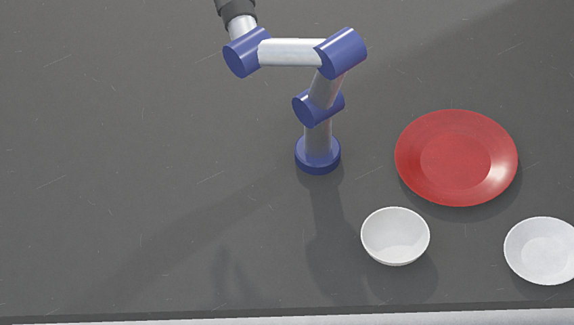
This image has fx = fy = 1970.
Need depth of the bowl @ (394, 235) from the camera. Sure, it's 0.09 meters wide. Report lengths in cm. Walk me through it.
Actual size = 9.0 cm (from the question)
Edge pixels: (372, 213), (417, 258)
Size in pixels = sqrt((417 - 372)**2 + (258 - 213)**2) = 64 px
Distance = focal length * actual size / size in pixels = 1970 * 9.0 / 64 = 277.0 cm
